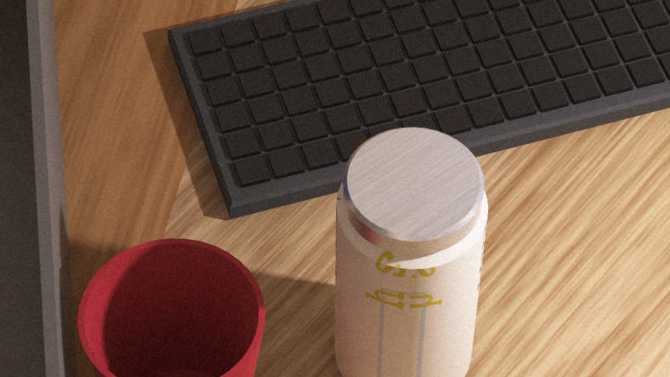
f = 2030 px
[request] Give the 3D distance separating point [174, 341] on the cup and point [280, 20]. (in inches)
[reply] Straight line: 9 inches.
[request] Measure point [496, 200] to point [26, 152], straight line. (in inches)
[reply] They're about 10 inches apart.
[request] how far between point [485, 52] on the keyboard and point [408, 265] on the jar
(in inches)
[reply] ~10 inches
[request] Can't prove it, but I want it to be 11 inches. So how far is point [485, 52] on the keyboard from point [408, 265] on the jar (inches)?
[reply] ~10 inches
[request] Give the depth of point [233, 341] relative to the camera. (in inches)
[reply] It's about 39 inches away.
